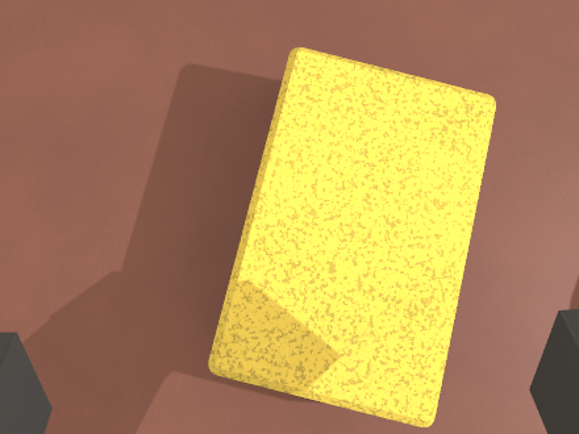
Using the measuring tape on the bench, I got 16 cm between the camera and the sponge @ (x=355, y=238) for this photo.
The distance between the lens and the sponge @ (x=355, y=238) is 16 cm.
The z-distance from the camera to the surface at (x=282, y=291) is 16 cm.
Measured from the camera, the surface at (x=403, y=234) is 16 cm away.
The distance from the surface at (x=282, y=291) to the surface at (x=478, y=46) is 11 cm.
